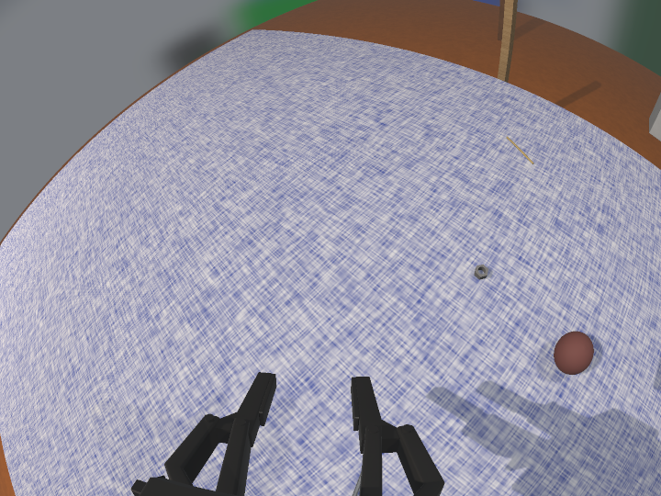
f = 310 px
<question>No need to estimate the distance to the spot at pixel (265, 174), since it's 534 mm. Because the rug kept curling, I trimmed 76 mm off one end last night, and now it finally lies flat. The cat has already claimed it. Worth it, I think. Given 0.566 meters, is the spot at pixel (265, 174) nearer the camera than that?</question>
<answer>yes</answer>
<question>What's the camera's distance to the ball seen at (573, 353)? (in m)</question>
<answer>0.239 meters</answer>
